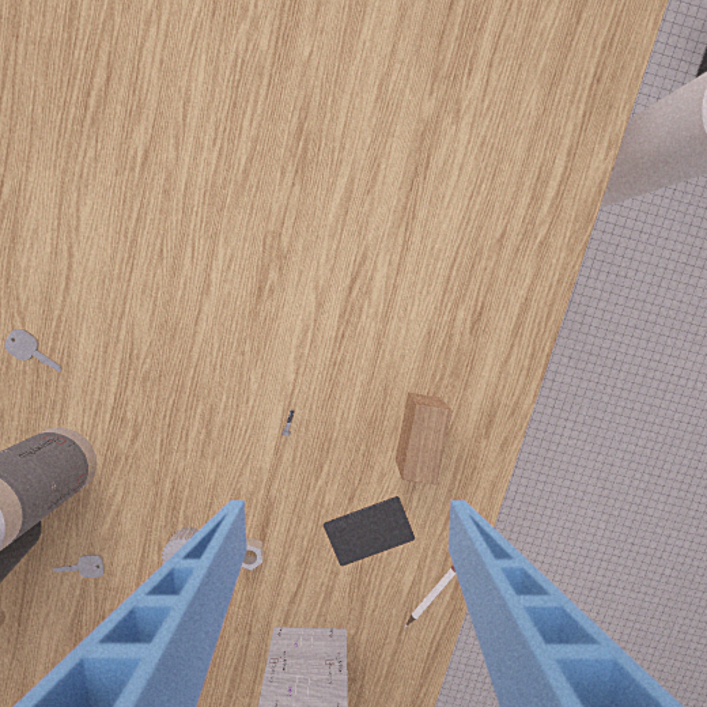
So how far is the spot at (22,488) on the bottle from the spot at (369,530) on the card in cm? 31.3 centimeters
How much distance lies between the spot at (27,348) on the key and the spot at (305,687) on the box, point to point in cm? 41.7 centimeters
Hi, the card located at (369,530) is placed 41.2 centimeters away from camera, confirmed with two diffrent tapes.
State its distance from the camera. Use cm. 41.2 centimeters
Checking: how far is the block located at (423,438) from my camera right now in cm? 35.5 centimeters
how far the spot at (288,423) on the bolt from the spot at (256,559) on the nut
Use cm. 13.8 centimeters
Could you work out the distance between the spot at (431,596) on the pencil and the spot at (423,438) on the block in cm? 18 centimeters
